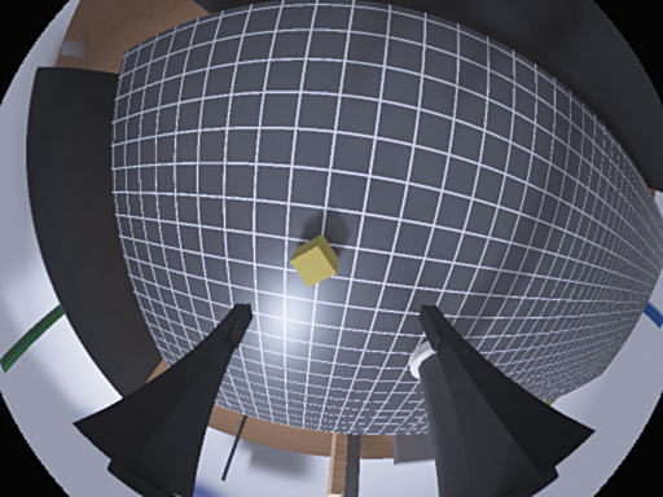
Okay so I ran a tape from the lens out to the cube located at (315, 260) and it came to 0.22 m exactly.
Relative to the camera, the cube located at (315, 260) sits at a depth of 0.22 m.
